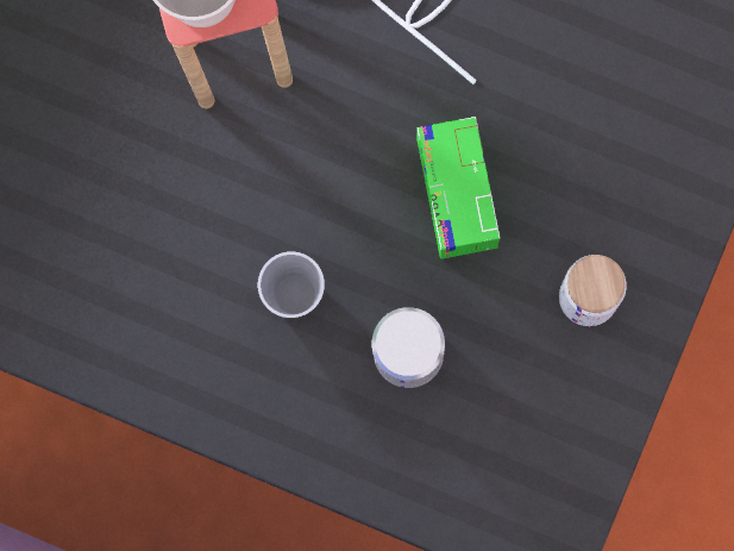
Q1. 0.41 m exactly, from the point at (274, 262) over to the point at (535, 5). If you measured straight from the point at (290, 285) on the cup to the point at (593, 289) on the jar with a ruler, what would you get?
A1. ~0.34 m.

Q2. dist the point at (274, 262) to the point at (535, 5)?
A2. 0.41 m.

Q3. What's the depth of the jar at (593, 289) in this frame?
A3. ~2.55 m.

